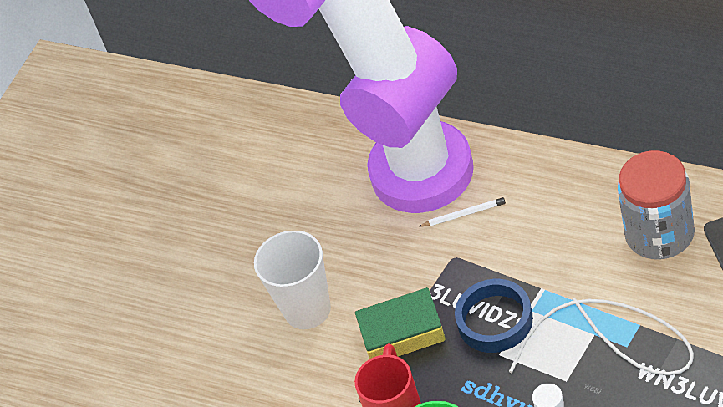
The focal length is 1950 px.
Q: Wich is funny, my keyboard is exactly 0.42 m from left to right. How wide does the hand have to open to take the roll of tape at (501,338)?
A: 0.09 m
